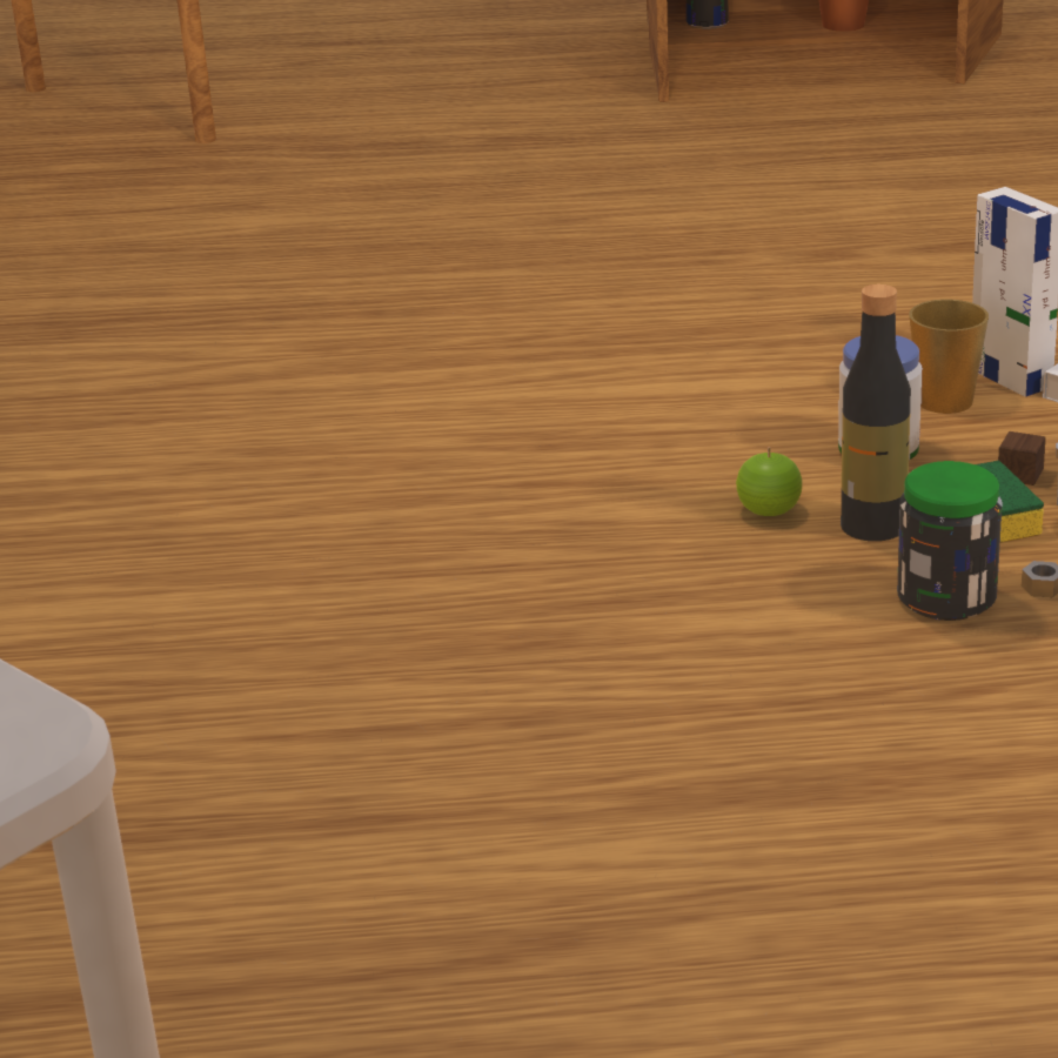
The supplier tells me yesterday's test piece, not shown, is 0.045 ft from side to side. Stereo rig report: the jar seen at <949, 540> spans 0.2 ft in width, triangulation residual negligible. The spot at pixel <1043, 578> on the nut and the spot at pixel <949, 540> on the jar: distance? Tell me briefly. 0.3 ft
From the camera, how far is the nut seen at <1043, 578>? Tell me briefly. Depth: 4.5 ft.
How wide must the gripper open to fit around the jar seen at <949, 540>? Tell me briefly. Using the given value, 0.2 ft.
